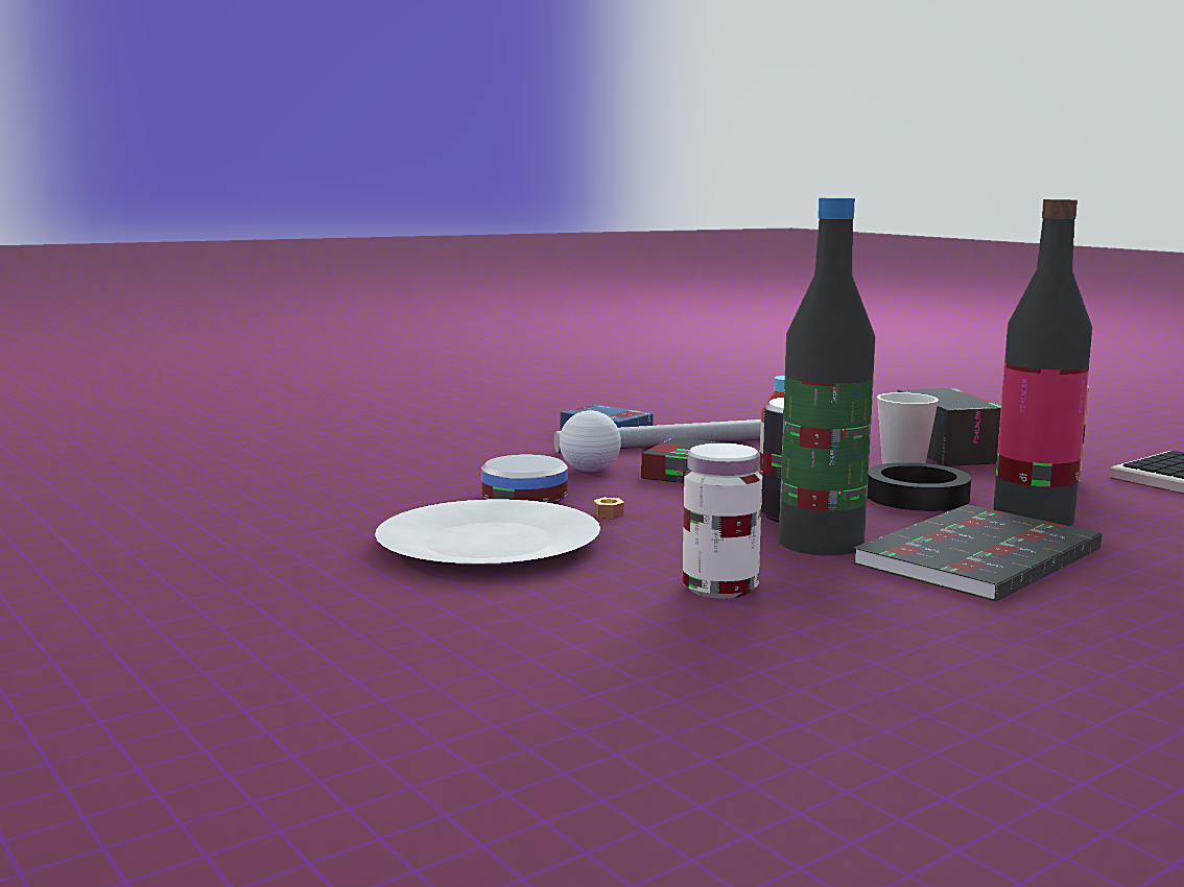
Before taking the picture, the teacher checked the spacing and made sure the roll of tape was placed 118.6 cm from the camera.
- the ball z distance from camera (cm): 128.5
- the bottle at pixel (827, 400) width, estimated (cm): 7.4
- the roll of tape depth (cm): 118.6
